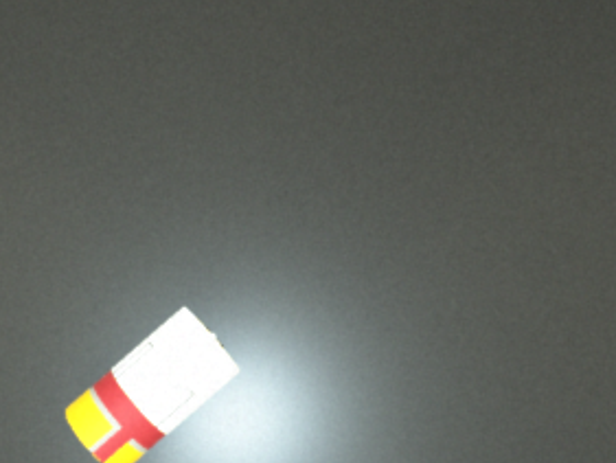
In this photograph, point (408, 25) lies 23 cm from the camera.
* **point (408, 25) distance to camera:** 23 cm
